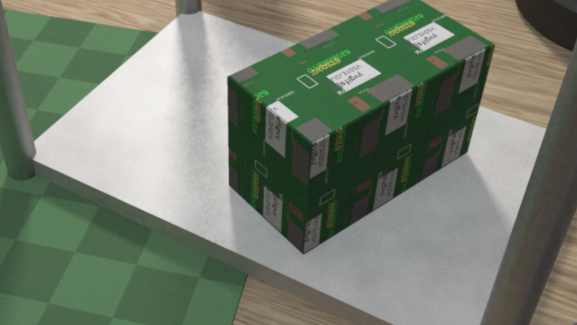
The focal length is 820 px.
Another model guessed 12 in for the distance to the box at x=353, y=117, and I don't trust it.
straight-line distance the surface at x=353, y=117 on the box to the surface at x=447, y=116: 3 in.
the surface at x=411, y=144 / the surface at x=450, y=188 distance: 2 in.
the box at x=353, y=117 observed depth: 15 in.
